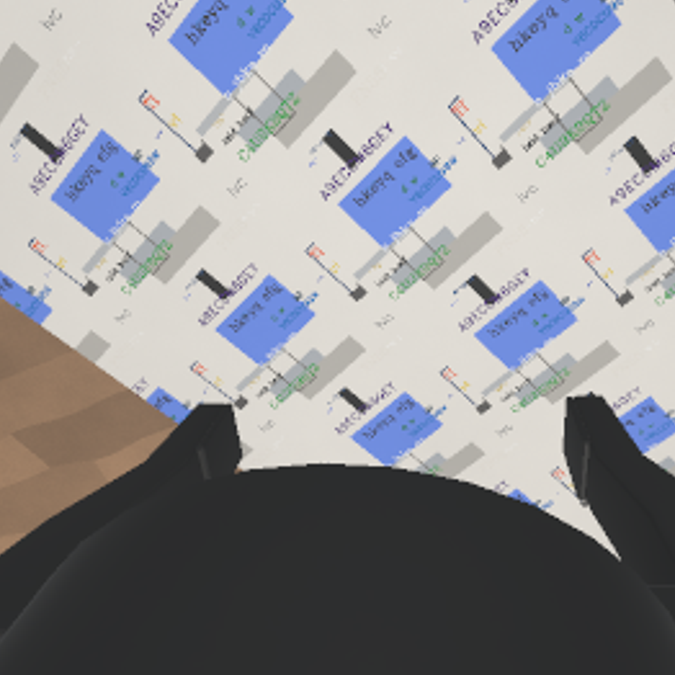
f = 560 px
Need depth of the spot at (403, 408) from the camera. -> 195 mm
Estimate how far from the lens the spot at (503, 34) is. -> 137 mm
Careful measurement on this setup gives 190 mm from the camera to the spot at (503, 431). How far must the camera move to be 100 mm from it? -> 90 mm
